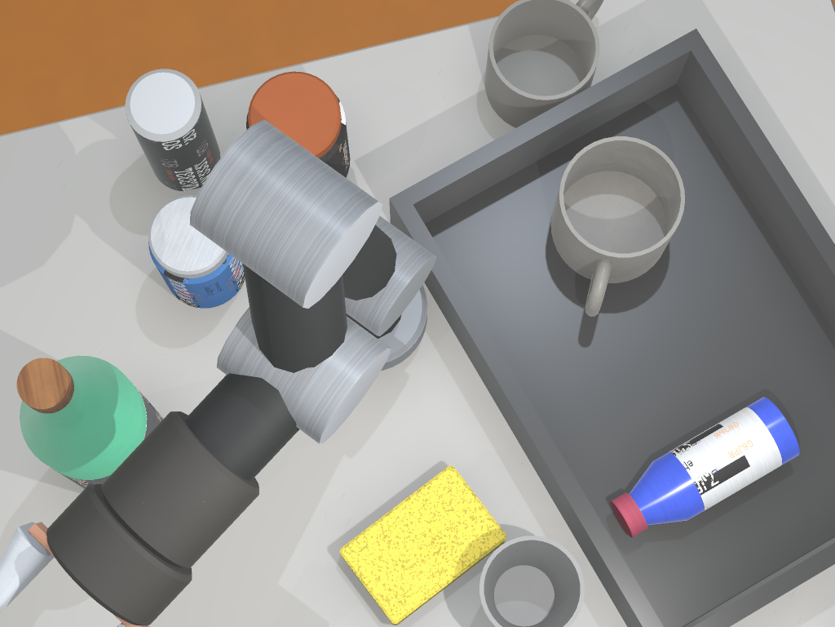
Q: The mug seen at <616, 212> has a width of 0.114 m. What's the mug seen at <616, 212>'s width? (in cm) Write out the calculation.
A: Actual span = 11.4 cm (from the question)
Answer: 11.4 cm
